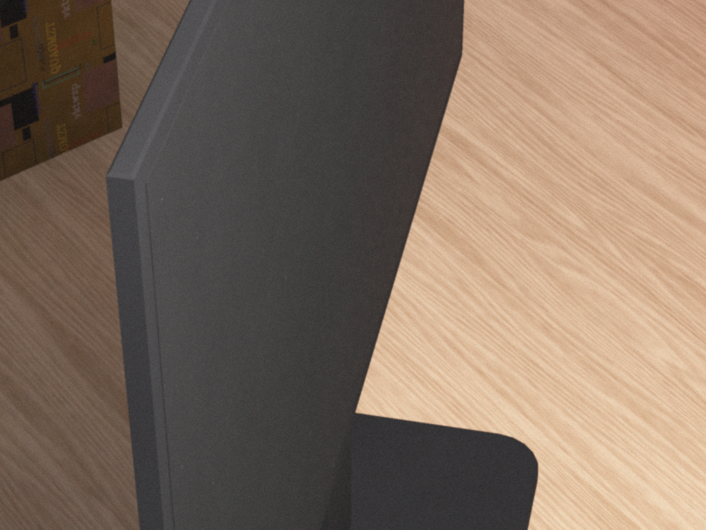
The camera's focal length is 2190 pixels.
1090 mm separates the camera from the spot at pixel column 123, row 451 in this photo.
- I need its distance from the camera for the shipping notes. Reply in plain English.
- Along the camera's viewing axis, the spot at pixel column 123, row 451 is 1090 mm out.
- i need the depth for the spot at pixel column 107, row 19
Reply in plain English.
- Measured from the camera, the spot at pixel column 107, row 19 is 1240 mm away.
